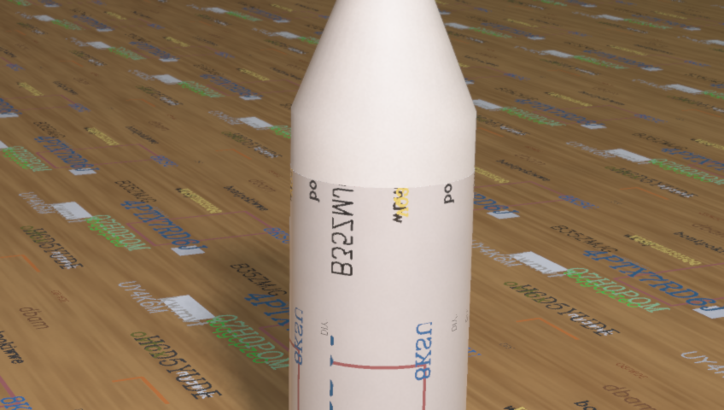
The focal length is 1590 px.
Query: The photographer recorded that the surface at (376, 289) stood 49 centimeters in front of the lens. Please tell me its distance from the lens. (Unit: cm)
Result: The stated value is 49 centimeters.
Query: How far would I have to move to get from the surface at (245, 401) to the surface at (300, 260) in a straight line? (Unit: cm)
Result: Straight line: 12.2 centimeters.
